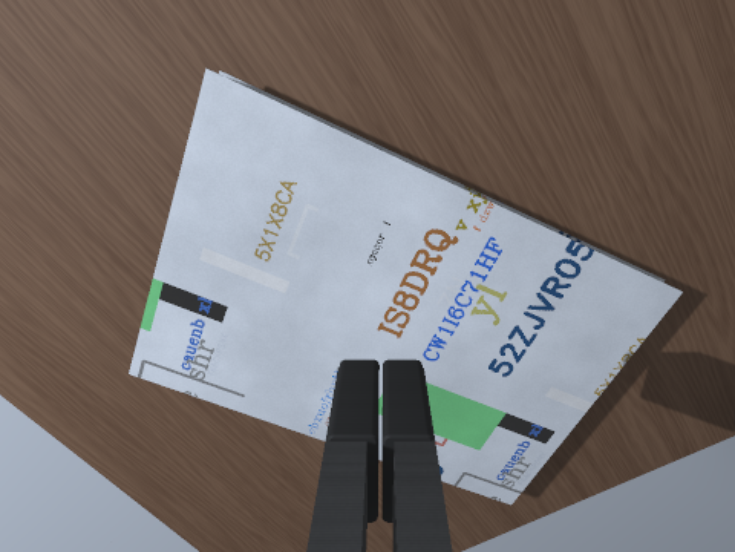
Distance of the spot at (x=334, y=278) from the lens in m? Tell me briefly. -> Looks like 0.2 m.
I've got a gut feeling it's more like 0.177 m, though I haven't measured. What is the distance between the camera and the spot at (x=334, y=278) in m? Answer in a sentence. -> Its depth is about 0.2 m.
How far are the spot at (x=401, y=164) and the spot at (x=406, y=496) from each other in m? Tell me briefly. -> Somewhere around 0.133 m.
